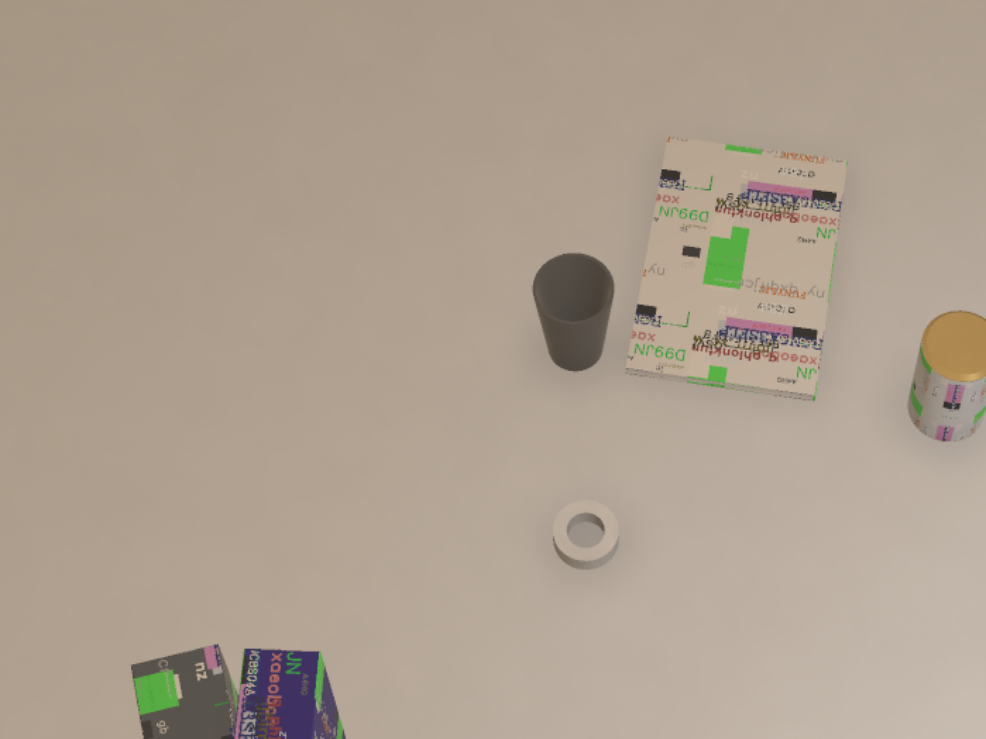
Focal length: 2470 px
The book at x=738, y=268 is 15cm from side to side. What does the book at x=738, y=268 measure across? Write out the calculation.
Actual size: about 15.0 cm (from the question)
There's nothing to calculate: the width is 15.0 cm.
